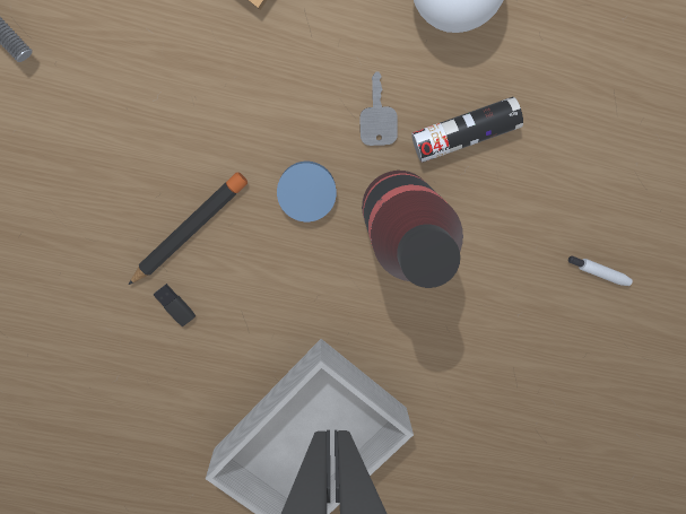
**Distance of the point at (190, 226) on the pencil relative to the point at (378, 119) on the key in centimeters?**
The vector from the point at (378, 119) on the key to the point at (190, 226) on the pencil has a length of 14.8 cm.

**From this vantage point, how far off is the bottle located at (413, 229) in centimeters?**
The distance from the camera to the bottle located at (413, 229) is 29 cm.

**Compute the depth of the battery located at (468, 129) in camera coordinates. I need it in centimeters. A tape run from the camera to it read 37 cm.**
The depth of the battery located at (468, 129) is 37 cm.

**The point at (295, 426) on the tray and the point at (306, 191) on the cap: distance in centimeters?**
Measured in 3D, the distance from the point at (295, 426) on the tray to the point at (306, 191) on the cap is 18.9 cm.

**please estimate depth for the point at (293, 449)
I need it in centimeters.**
The camera sees the point at (293, 449) at a depth of 45.7 cm.

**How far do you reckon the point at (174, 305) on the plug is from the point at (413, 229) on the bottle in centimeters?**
Going straight from the point at (174, 305) on the plug to the point at (413, 229) on the bottle covers 20.5 cm.

